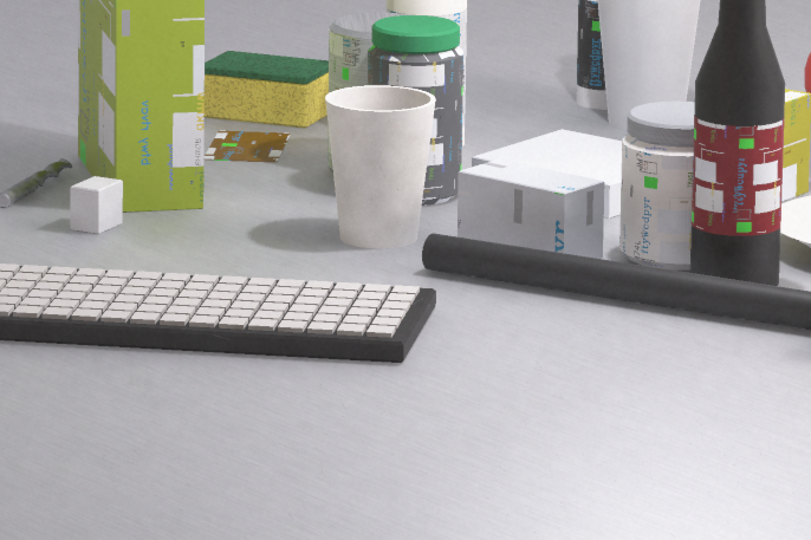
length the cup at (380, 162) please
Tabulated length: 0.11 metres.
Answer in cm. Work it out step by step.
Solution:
Actual span ≈ 11.0 cm (from the question)
No estimate is needed, so the answer is 11.0 cm.
